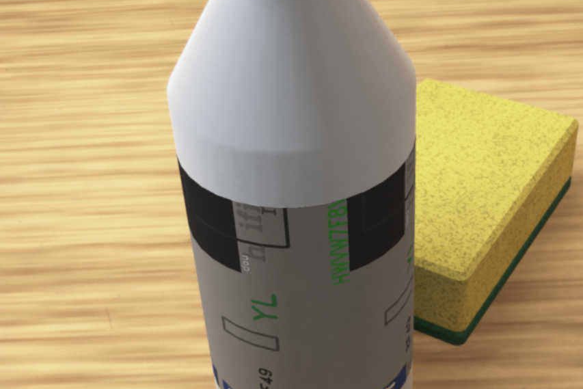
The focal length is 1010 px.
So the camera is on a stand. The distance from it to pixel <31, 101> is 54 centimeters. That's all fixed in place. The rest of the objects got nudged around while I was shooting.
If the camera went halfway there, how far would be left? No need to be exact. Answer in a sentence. That comes to 27 centimeters.
